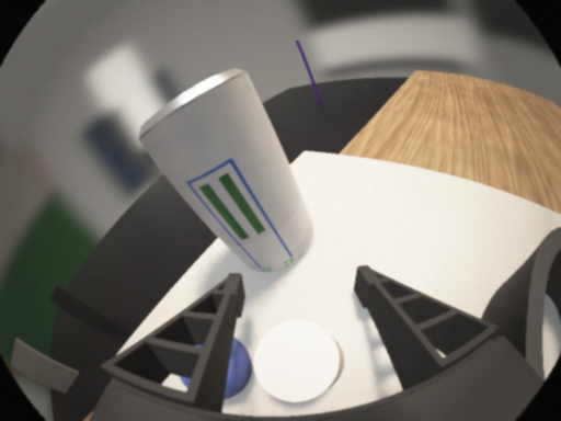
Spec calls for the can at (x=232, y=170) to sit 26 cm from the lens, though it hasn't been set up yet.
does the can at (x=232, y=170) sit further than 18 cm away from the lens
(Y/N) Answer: N
